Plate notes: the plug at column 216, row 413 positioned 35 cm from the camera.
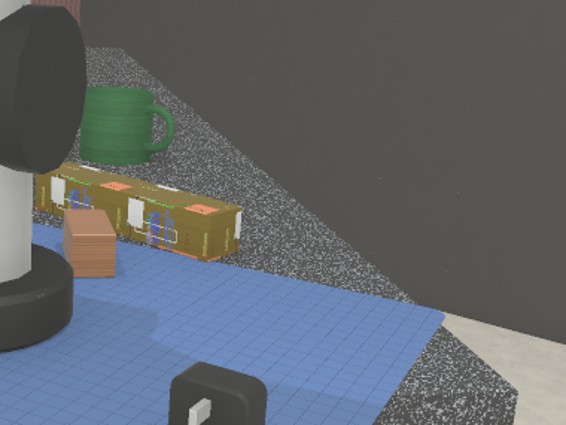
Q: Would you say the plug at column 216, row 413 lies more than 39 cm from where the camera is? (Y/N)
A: N.
